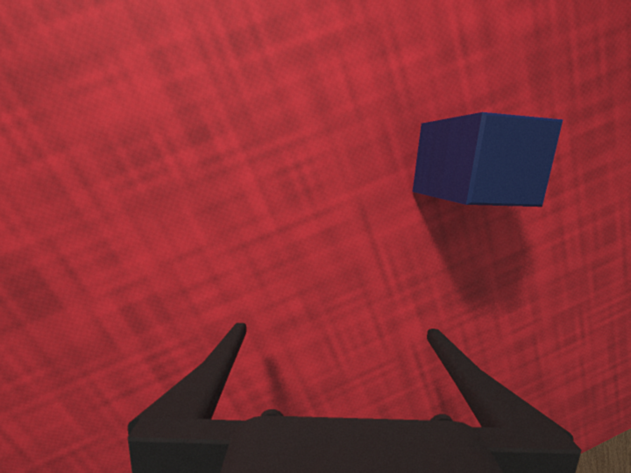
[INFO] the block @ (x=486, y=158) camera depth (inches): 3.7
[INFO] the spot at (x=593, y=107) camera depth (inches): 5.4
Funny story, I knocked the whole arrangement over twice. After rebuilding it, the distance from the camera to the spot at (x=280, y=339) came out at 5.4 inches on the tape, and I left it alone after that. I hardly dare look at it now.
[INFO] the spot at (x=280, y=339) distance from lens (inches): 5.4
